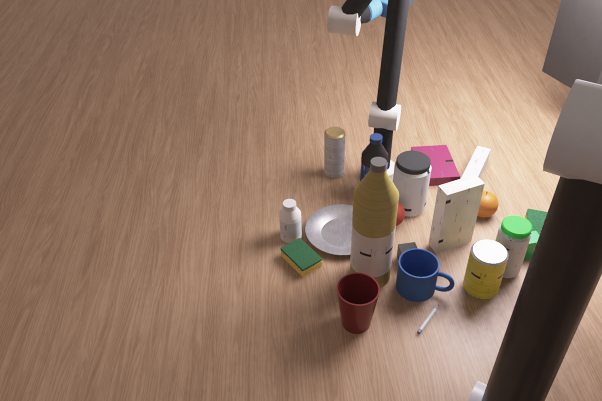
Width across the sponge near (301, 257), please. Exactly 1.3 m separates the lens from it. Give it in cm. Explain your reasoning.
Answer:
Depth ≈ 130.0 cm (given)
Endpoints: (292, 266), (310, 247)
Size in pixels = √((310 - 292)² + (266 - 247)²) = 26 px
Focal length ≈ 580 px
Actual size = depth · size in pixels / focal length = 130.0 · 26 / 580 = 5.8 cm
